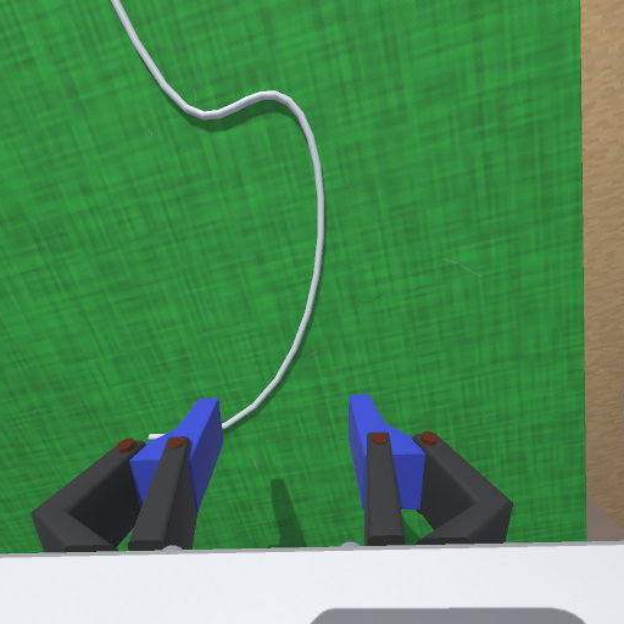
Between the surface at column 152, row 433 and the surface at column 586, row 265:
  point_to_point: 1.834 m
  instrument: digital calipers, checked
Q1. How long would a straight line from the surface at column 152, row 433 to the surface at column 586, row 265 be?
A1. 1.834 m

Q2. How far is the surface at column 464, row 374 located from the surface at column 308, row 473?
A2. about 0.136 m

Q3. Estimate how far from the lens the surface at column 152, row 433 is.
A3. about 0.226 m

